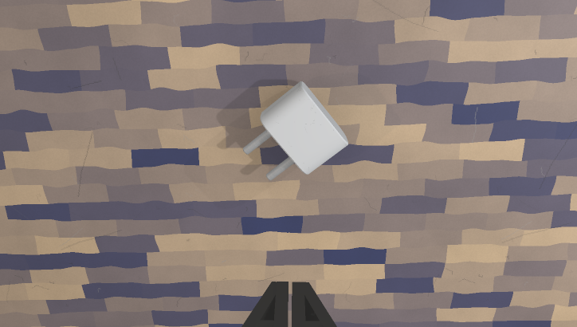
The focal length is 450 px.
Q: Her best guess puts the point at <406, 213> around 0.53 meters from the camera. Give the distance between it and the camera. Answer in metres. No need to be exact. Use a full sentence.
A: The point at <406, 213> has a depth from the camera of 0.26 meters.
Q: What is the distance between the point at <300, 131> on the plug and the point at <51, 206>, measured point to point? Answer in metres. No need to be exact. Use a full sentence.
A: The straight-line distance between the point at <300, 131> on the plug and the point at <51, 206> is 0.16 meters.
